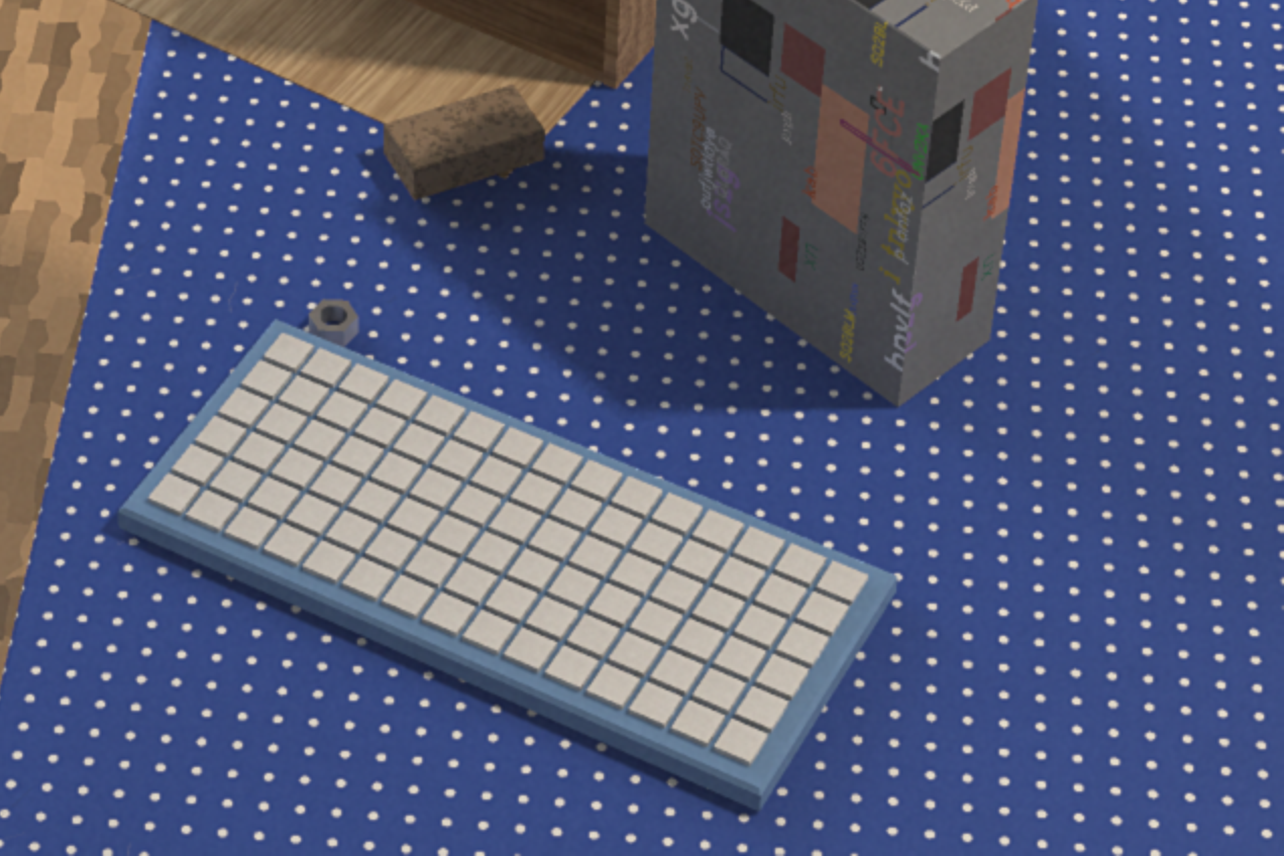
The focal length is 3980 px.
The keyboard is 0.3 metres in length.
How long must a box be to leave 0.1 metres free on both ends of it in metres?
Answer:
0.5 metres
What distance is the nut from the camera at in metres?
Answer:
1.77 metres
